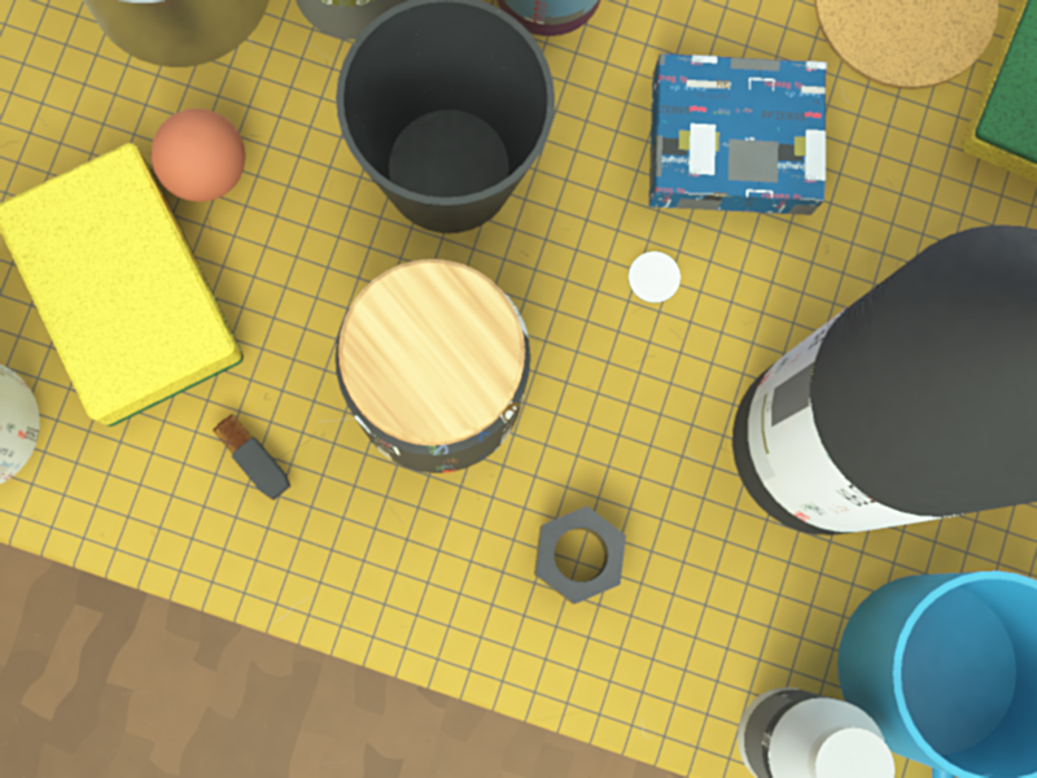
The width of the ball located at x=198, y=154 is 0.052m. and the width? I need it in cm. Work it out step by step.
Real span ≈ 5.2 cm (as stated)
So the width is 5.2 cm.
